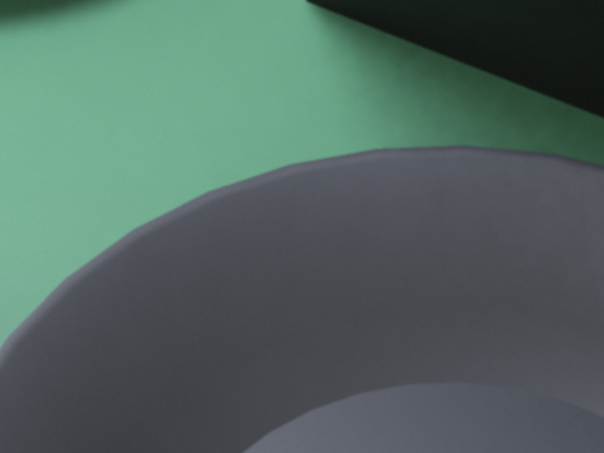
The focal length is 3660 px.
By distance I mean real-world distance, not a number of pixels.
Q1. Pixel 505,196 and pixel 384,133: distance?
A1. 4.6cm or so.

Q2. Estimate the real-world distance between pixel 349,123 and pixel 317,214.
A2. About 4.6cm, straight-line.

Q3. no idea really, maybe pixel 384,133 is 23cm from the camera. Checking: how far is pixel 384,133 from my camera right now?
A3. Roughly 78.1cm.

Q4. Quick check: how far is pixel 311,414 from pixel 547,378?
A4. 4.8cm or so.

